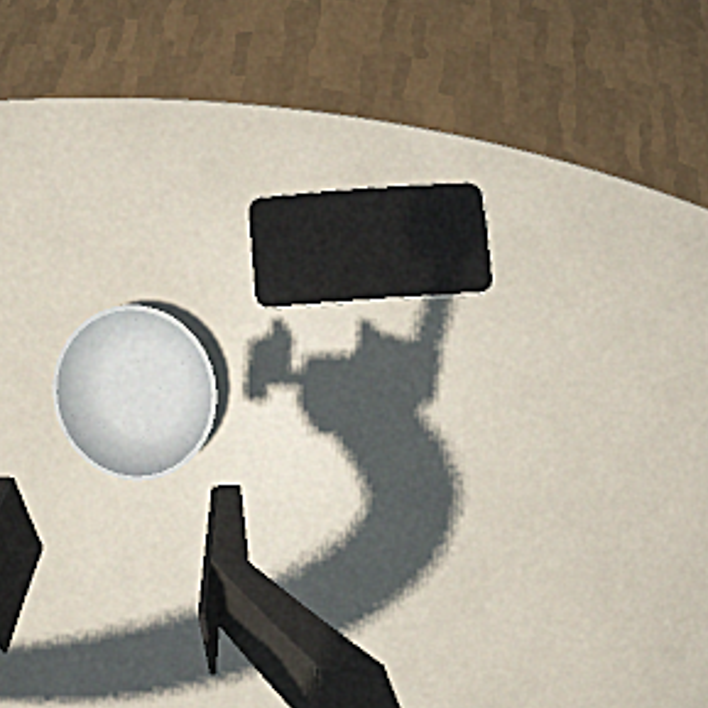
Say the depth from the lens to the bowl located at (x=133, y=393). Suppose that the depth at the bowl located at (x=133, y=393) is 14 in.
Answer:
14 in.
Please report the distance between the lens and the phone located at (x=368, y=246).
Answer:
14 in.
